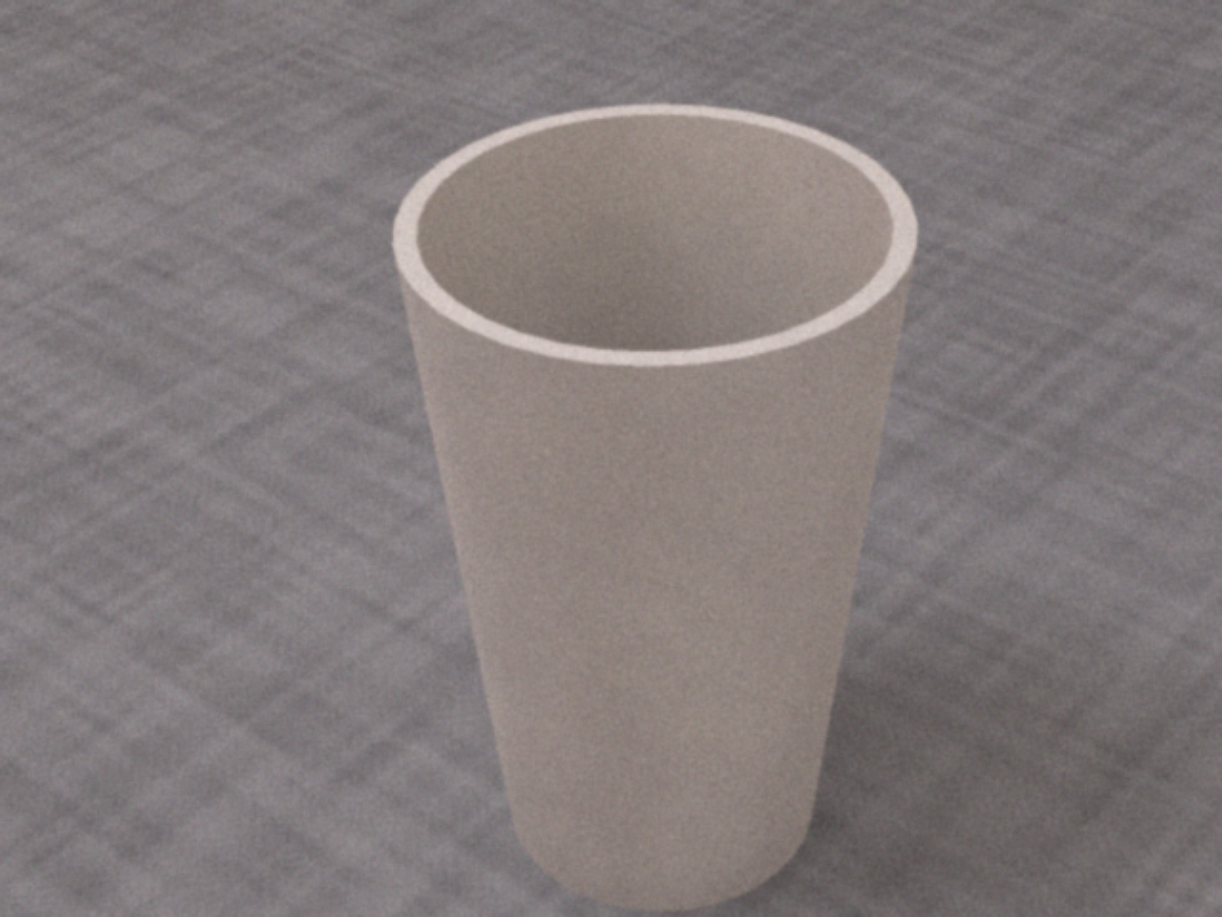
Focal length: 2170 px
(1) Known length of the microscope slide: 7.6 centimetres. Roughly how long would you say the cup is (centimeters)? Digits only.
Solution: 11.3
